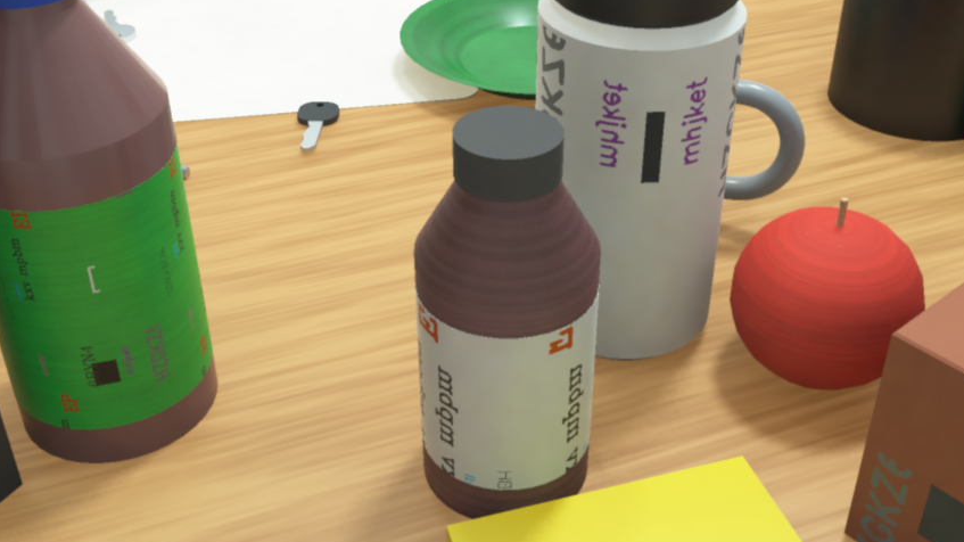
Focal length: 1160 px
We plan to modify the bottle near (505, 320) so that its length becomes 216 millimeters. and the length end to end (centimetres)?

12.3 centimeters

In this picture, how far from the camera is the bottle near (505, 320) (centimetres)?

31.1 centimeters

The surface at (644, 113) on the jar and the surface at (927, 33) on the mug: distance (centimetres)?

23.5 centimeters

